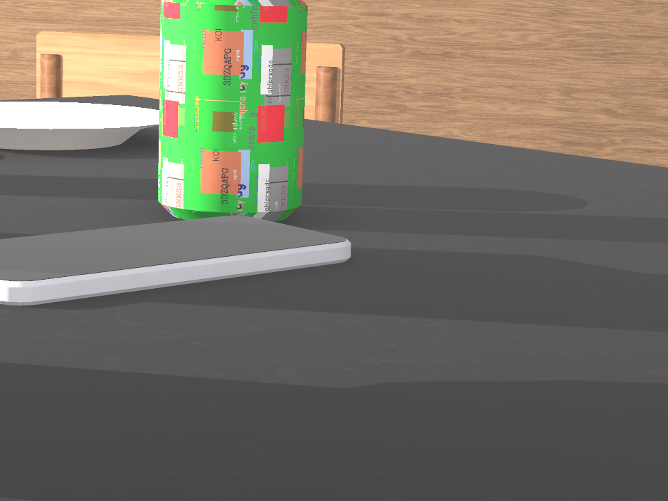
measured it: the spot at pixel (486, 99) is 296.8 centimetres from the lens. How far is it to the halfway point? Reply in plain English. Going by the figure you gave, it's 148.4 centimetres.
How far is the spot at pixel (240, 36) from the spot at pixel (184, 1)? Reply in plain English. 2.9 centimetres
